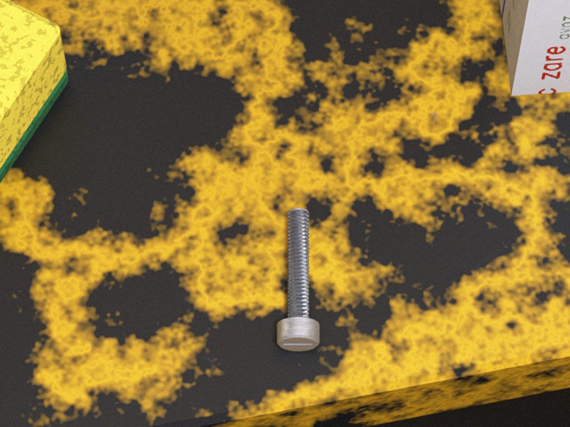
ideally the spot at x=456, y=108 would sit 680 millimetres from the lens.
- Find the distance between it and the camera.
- 677 millimetres.
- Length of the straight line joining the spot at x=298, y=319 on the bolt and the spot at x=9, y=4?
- 118 millimetres.
